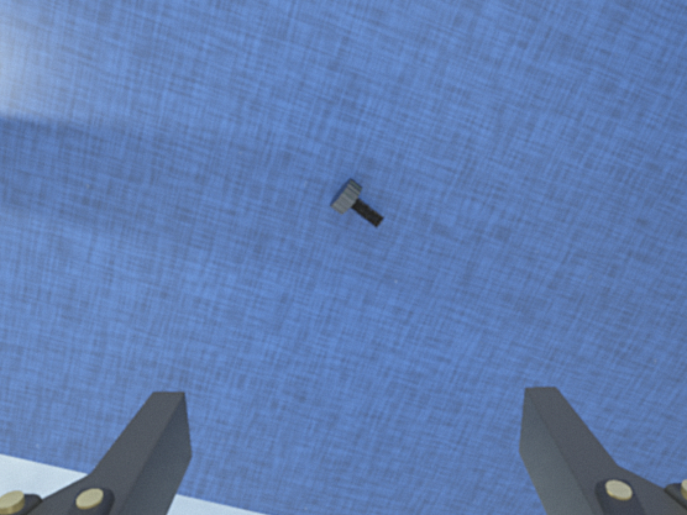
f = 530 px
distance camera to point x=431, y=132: 354 millimeters
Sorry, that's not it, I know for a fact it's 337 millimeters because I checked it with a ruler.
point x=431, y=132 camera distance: 337 millimeters
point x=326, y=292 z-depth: 375 millimeters
